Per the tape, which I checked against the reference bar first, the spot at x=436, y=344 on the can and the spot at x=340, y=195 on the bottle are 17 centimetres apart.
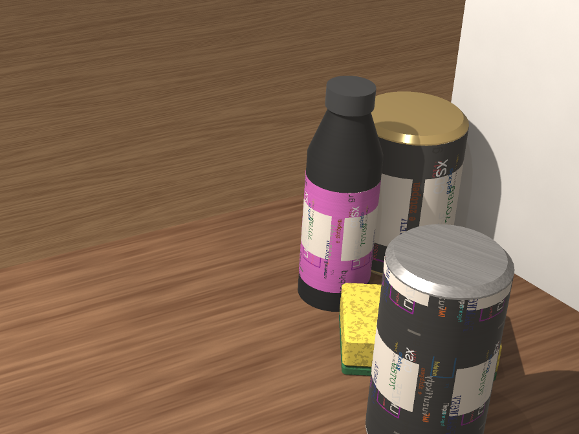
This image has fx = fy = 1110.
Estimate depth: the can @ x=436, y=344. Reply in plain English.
Seen from the camera, the can @ x=436, y=344 lies at a depth of 62.3 centimetres.
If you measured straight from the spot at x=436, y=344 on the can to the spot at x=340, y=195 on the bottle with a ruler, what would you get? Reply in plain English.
The direct distance between the spot at x=436, y=344 on the can and the spot at x=340, y=195 on the bottle works out to 17 centimetres.
